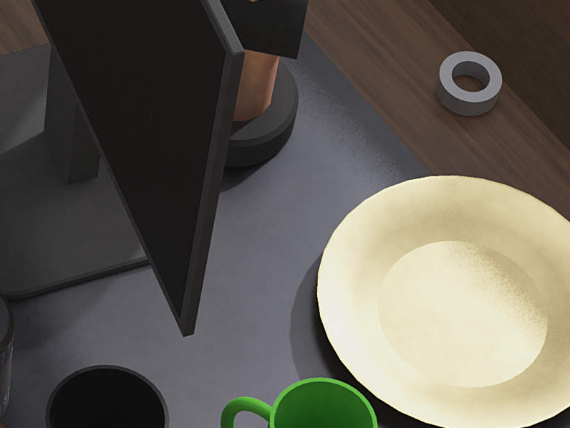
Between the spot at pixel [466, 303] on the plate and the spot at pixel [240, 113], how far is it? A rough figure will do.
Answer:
0.2 m
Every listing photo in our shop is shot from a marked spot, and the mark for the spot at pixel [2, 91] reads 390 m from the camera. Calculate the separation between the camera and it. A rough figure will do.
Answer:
It looks closer to 2.2 m, so I'd double-check that 390 m.
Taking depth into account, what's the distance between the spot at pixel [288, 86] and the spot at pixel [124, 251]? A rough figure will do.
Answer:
0.2 m
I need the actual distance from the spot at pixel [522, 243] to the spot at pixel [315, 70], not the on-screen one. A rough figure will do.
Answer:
0.2 m
